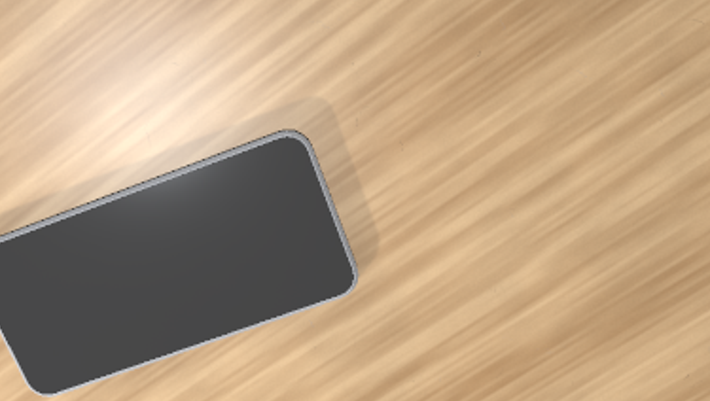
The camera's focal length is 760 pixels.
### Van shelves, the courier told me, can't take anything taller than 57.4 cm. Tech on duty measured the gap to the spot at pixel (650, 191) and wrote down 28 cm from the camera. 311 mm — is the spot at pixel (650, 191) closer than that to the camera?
yep

